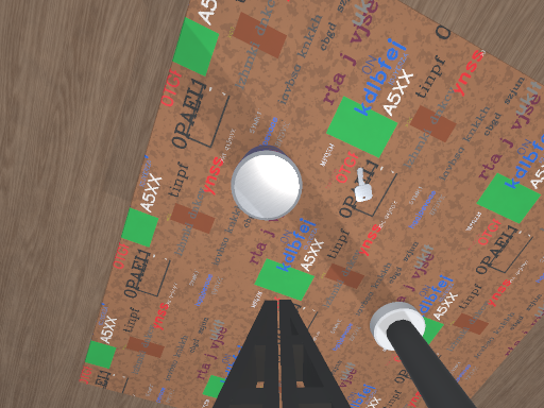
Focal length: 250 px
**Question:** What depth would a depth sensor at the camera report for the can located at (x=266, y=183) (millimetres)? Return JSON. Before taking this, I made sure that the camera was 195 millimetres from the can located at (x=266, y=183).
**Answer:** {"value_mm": 195}

